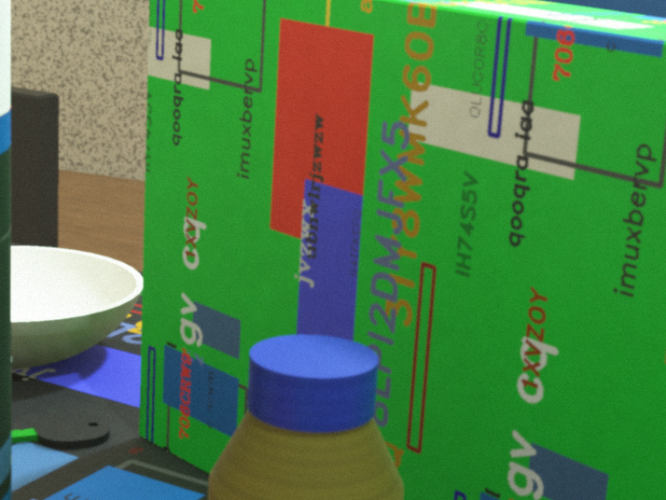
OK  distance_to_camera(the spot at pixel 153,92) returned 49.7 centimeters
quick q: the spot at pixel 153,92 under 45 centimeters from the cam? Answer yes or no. No
